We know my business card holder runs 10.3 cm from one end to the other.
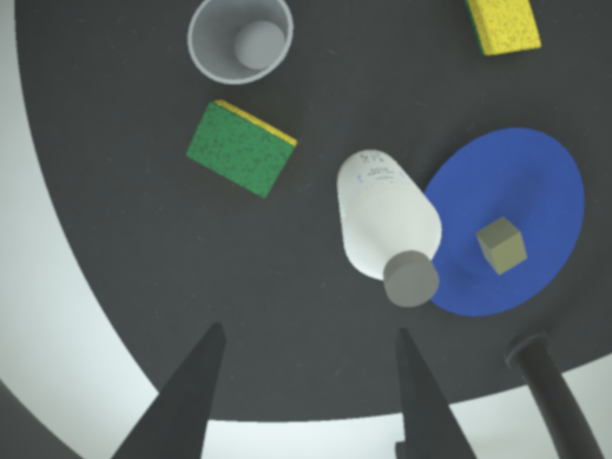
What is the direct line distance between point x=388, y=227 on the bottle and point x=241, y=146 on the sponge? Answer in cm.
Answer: 16.8
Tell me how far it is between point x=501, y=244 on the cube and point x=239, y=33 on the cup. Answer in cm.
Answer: 35
